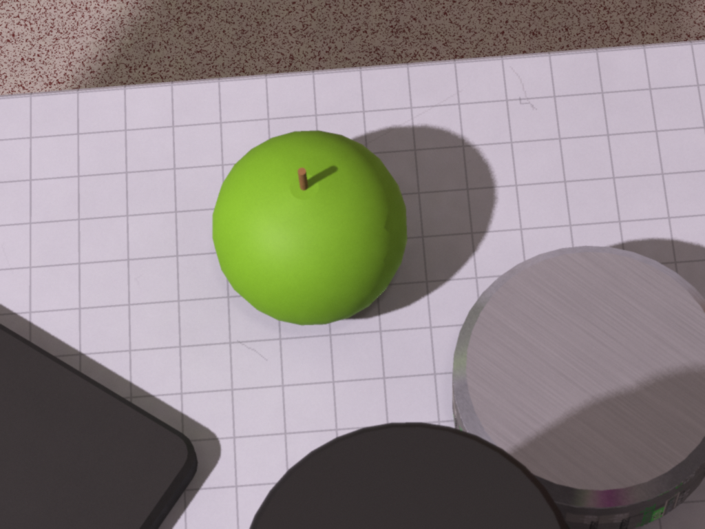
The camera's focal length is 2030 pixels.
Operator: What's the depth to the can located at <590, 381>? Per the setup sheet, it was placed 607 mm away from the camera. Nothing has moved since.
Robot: 607 mm
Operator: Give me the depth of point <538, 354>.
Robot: 611 mm
